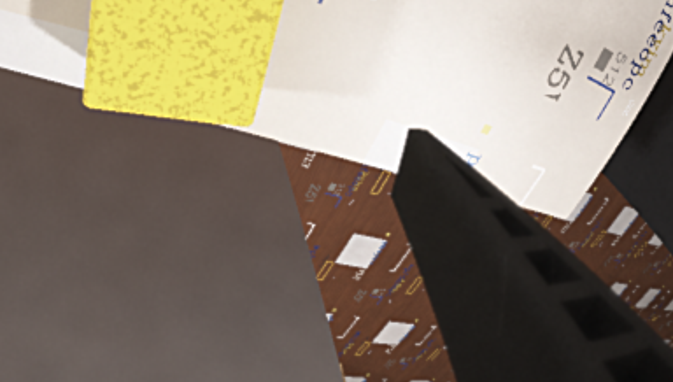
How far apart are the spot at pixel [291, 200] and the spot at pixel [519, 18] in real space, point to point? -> ~21.3 inches
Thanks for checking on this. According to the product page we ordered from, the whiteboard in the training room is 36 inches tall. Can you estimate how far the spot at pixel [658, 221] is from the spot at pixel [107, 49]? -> ~18.9 inches
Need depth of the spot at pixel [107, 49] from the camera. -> ~6.4 inches
